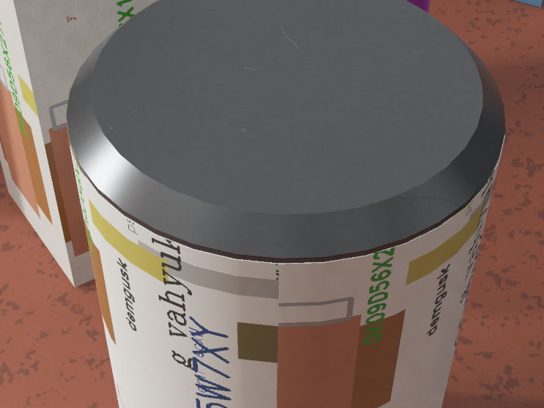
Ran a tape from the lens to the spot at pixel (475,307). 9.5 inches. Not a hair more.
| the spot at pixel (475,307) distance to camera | 9.5 inches |
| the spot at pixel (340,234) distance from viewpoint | 4.4 inches |
